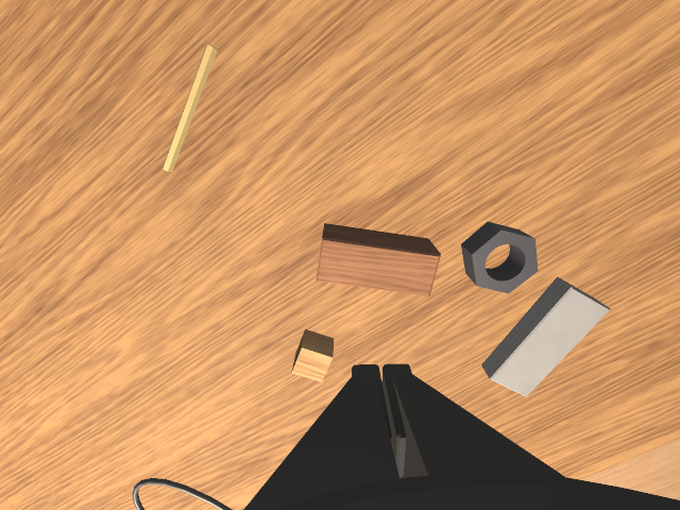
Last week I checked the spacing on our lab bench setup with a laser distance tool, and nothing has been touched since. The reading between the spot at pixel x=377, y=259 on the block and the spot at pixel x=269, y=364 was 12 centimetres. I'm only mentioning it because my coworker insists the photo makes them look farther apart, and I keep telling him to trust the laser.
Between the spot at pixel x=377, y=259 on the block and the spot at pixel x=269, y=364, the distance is 12 centimetres.
